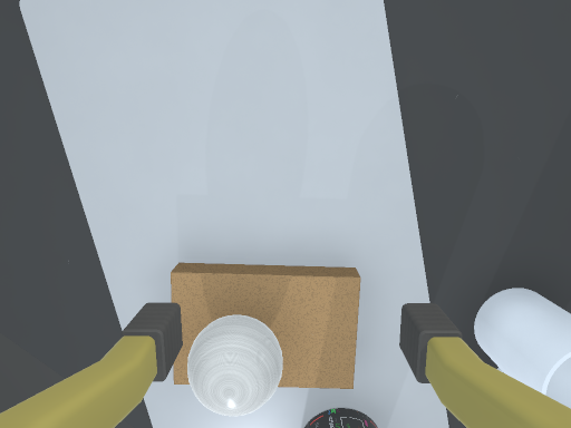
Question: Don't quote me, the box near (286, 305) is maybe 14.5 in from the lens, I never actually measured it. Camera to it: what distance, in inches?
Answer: 12 in

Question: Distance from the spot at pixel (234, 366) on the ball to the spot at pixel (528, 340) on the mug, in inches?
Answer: 7.9 in

